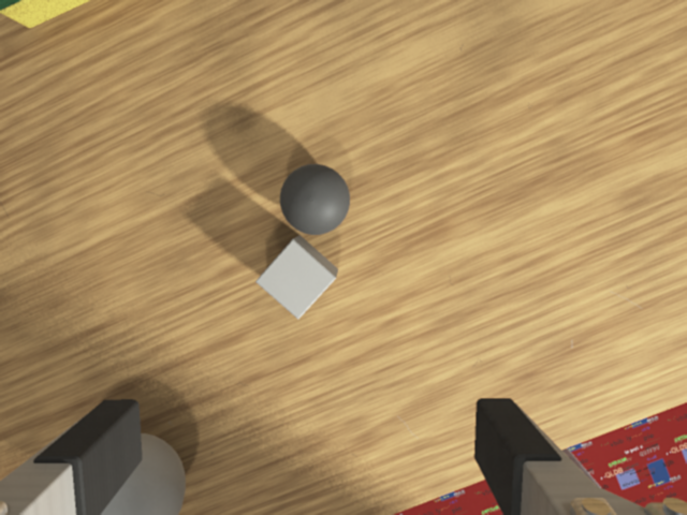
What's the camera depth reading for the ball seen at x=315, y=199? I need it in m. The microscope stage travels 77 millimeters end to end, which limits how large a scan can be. 0.233 m
